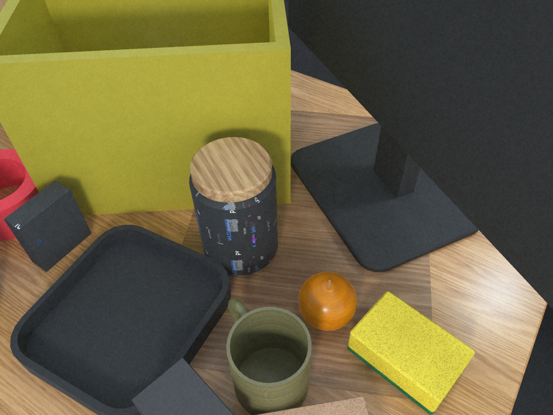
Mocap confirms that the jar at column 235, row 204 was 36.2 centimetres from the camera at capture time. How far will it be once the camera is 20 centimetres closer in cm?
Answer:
16.2 centimetres.
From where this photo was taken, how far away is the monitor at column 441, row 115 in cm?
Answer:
36 centimetres.
